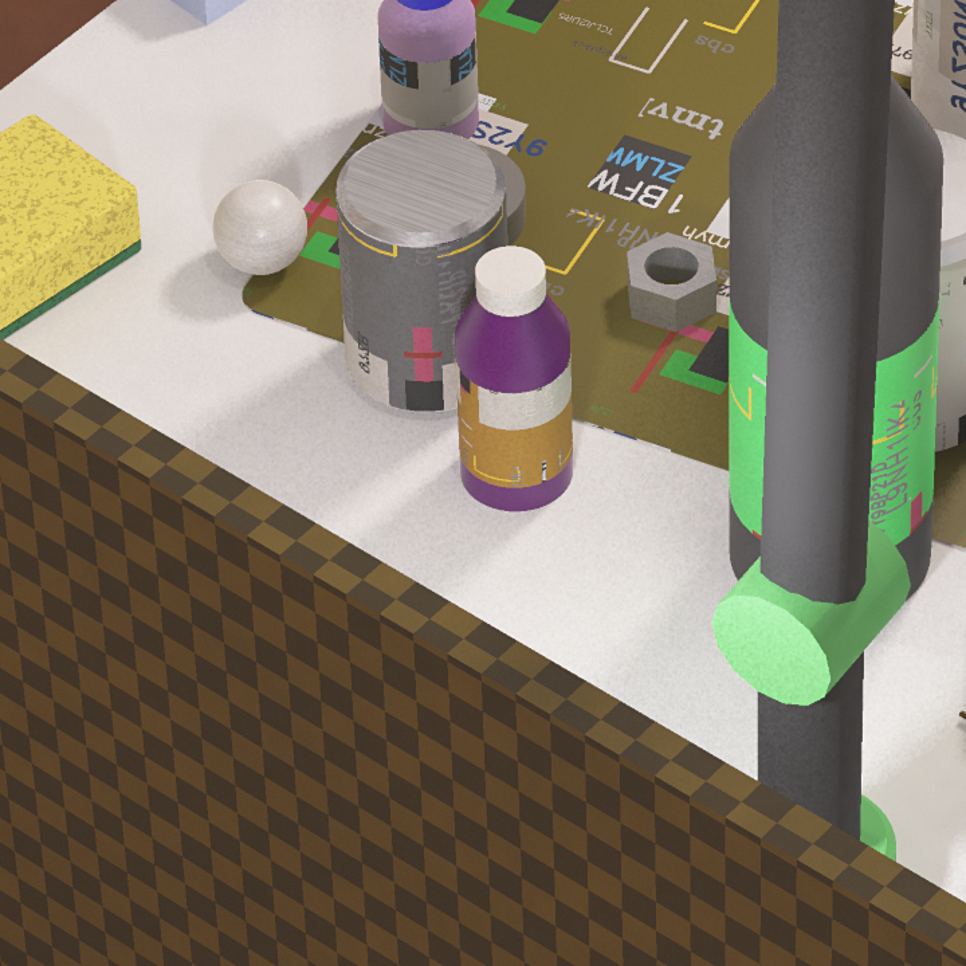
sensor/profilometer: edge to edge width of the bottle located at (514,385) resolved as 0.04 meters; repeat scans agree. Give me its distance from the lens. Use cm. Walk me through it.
Real span = 4.0 cm, as given
Opposite edges: (457, 380), (571, 377)
Span in pixels = √((571 - 457)² + (380 - 377)²) = 114 px
Focal length ≈ 6660 px
Distance from the camera = focal length · real span / span in pixels = 6660 · 4.0 / 114 = 233.7 cm
